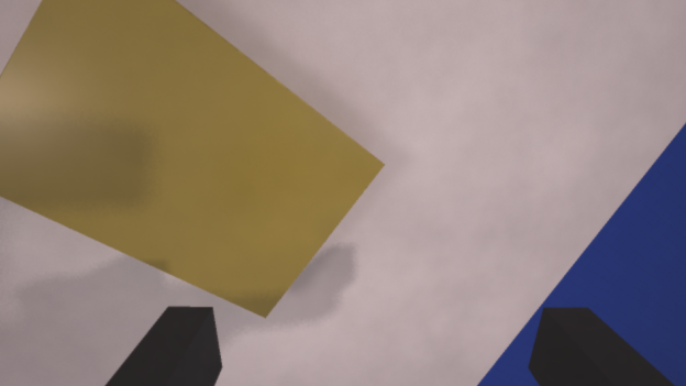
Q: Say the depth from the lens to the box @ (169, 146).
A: 132 mm.
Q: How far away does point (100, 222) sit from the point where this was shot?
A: 135 mm.
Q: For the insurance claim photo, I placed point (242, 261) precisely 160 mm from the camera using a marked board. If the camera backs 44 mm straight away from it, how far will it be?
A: 204 mm.
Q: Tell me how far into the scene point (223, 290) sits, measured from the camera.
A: 163 mm.
